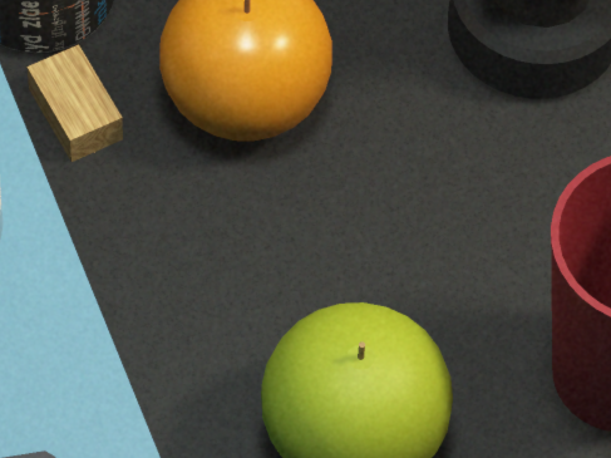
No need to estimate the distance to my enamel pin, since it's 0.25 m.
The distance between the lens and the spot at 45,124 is 1.358 m.
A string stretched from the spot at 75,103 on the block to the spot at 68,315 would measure 0.27 m.
